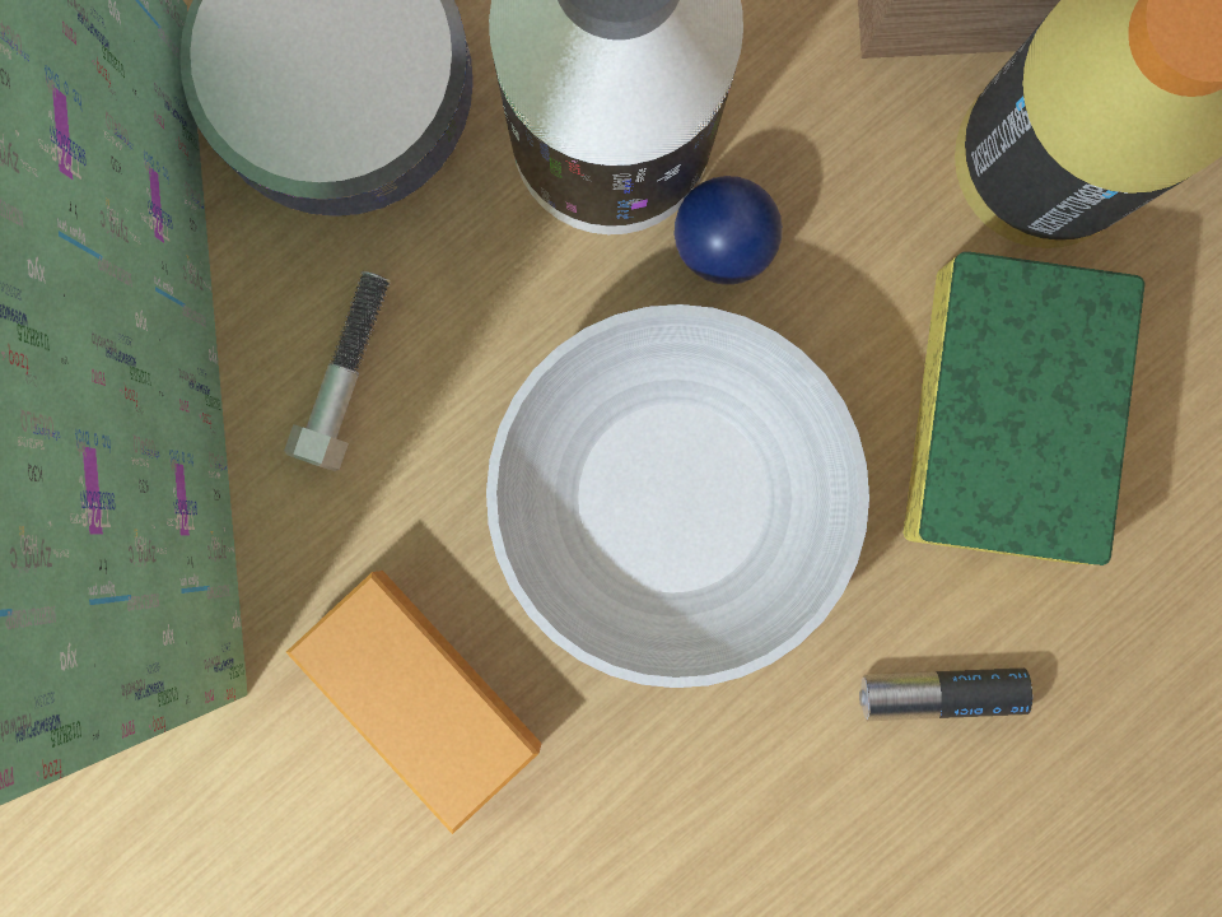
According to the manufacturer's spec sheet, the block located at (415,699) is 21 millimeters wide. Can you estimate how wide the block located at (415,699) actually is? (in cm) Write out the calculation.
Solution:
Real span ≈ 2.1 cm (as stated)
There's nothing to calculate: the width is 2.1 cm.
